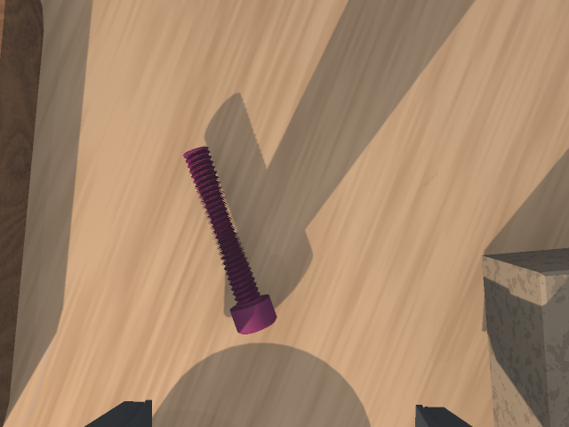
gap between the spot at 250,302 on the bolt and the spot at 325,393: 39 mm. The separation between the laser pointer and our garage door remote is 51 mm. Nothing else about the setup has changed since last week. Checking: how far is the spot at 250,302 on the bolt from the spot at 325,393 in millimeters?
39 millimeters.
